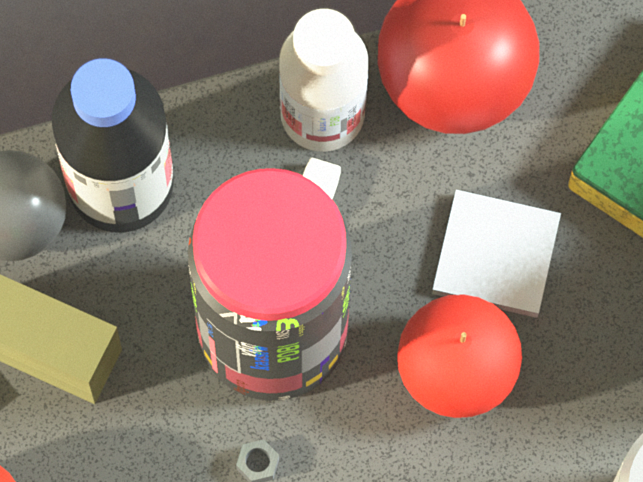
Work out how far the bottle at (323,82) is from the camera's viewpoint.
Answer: 4.4 ft.
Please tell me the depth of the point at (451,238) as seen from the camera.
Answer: 4.6 ft.
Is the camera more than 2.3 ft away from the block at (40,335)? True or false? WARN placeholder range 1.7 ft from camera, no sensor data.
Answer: True.
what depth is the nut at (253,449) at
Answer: 4.5 ft.
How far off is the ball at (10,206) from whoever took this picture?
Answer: 4.5 ft.
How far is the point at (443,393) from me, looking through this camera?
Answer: 4.4 ft.
